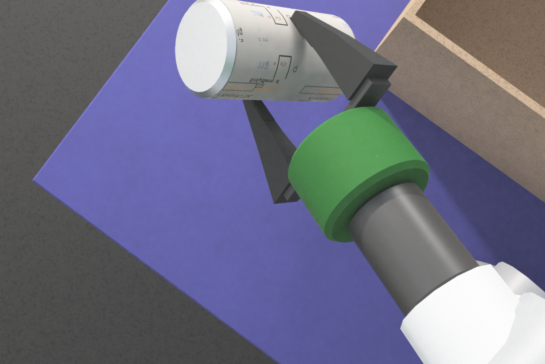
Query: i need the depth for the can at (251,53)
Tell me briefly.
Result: Close to 44 cm.
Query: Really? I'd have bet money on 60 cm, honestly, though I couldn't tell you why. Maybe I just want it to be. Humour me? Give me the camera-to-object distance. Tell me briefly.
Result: Close to 44 cm.
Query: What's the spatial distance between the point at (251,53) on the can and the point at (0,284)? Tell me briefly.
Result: Around 127.6 cm, point to point.
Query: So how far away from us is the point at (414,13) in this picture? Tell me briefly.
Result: Looks like 53.4 cm.
